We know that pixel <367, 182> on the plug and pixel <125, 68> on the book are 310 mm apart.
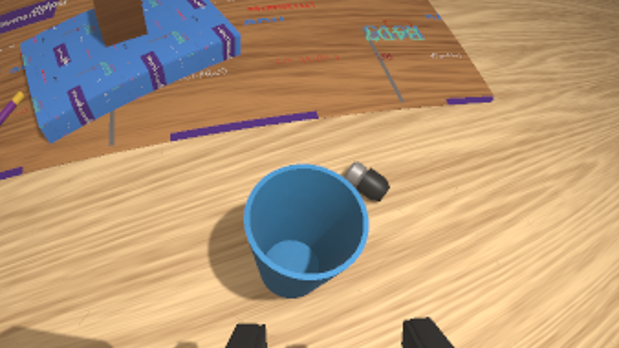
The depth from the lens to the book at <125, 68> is 417 mm.
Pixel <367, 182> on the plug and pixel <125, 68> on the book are 310 mm apart.
